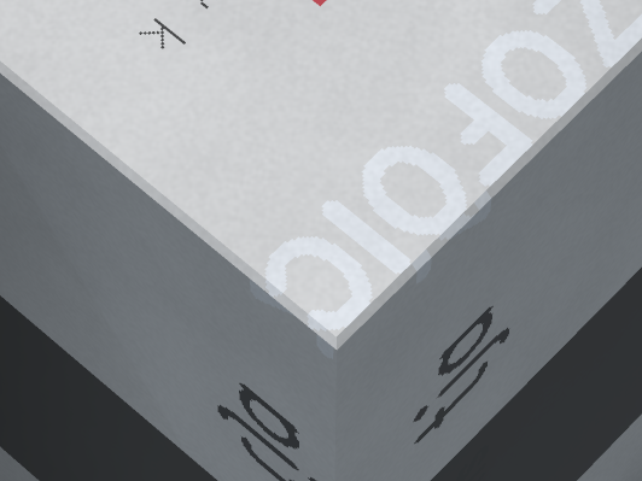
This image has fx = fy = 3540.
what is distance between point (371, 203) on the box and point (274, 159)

0.011 metres

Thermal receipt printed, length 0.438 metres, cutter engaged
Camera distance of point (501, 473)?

0.453 metres

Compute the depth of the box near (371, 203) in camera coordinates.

0.374 metres

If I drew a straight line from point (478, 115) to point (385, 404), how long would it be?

0.036 metres

